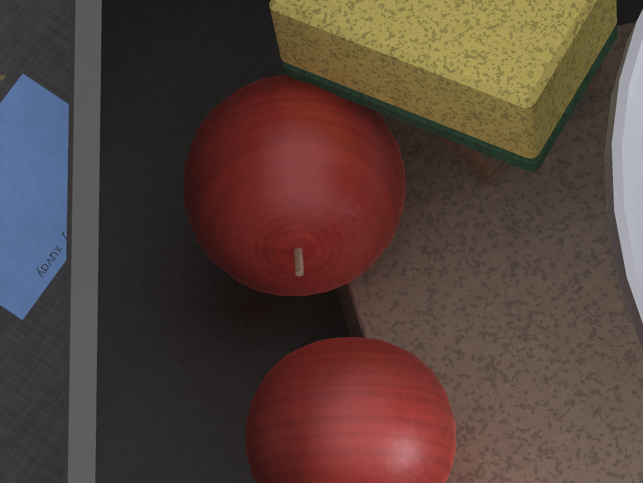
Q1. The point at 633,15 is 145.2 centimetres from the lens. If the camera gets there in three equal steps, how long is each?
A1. 48.4 centimetres

